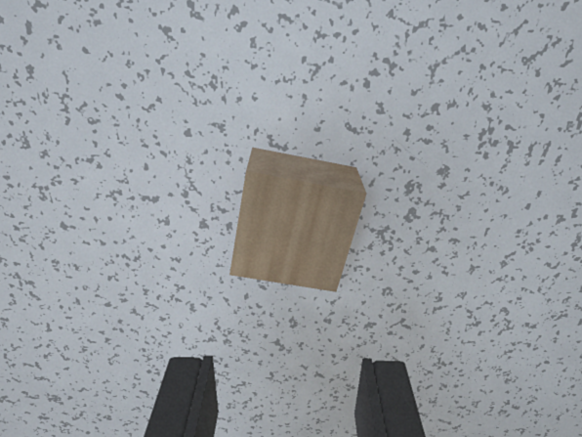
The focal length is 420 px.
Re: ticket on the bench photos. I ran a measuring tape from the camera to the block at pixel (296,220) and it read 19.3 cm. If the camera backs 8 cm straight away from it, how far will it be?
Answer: It works out to 27.3 cm.
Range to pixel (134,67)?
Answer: Along the camera's viewing axis, pixel (134,67) is 19.4 cm out.
